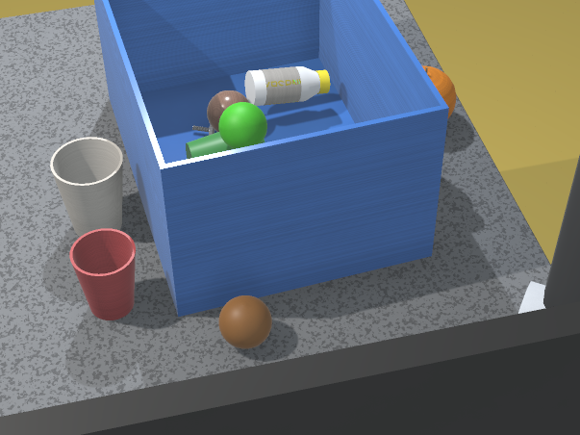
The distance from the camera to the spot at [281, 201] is 1.17 m.
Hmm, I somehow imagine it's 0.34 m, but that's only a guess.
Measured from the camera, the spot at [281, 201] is 1.17 m away.
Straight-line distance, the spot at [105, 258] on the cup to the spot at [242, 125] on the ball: 0.22 m.
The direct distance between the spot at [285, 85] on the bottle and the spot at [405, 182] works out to 0.28 m.
